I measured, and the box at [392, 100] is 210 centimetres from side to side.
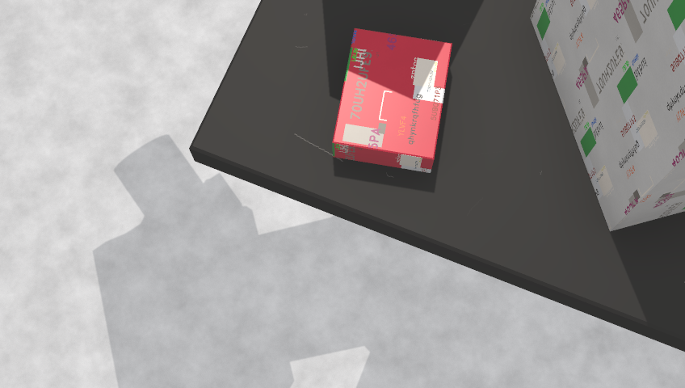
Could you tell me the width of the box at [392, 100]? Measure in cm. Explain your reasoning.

210 centimetres can't be right, so I'll go by the picture.
Distance ~ 60.4 cm
Edge pixels: (342, 91), (441, 108)
Apparent size = sqrt((441 - 342)**2 + (108 - 91)**2) = 100 px
Focal length ~ 940 px
Actual size = distance * apparent size / focal length = 60.4 * 100 / 940 = 6.4 cm
